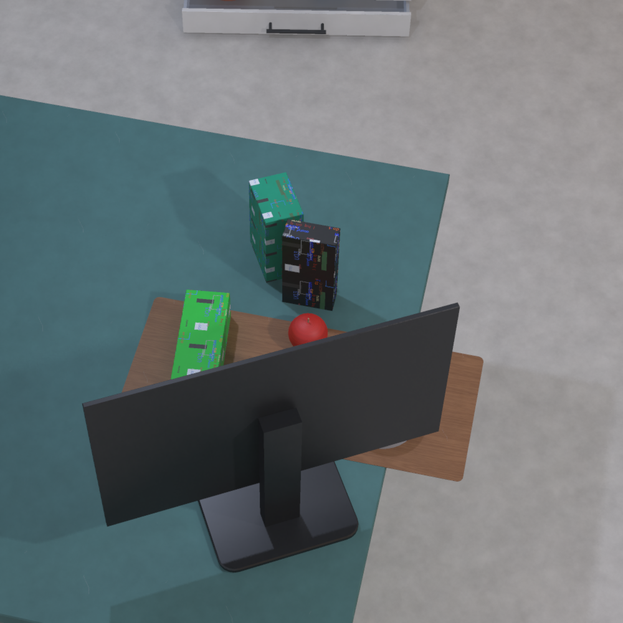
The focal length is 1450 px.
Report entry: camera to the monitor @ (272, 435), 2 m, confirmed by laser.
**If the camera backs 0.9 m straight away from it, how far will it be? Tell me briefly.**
It works out to 2.9 m.

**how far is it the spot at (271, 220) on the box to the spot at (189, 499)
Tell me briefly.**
I get 0.51 m.

